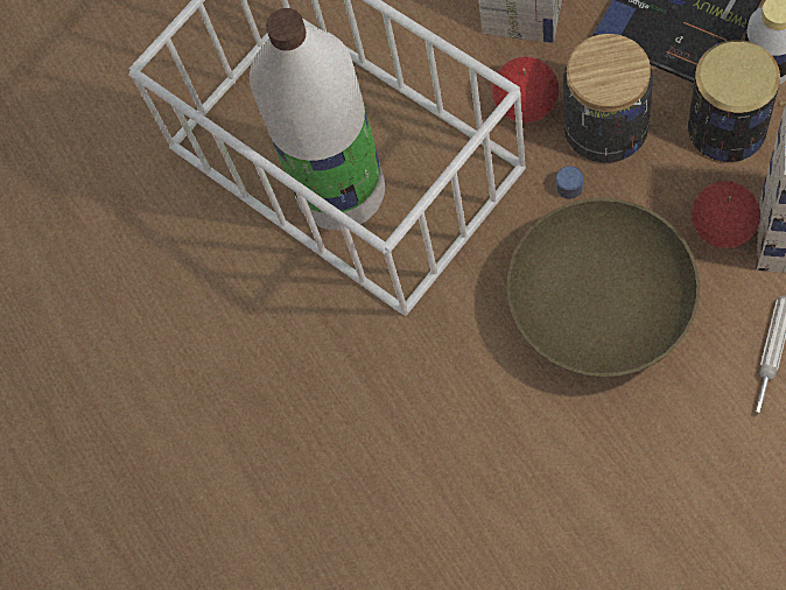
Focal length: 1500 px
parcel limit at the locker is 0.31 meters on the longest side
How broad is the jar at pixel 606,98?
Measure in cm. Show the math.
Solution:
Distance from the camera ≈ 136.0 cm
Endpoints: (563, 97), (651, 97)
Size in pixels = 651 − 563 = 88 px
Actual size = distance from the camera × size in pixels / focal length = 136.0 × 88 / 1500 = 8.0 cm
